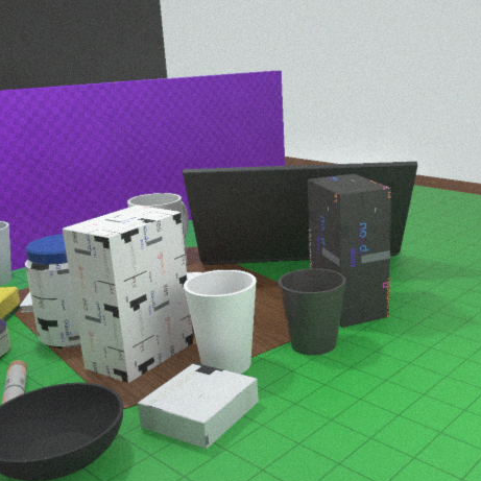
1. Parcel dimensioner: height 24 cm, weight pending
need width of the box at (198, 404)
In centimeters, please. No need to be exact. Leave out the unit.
9
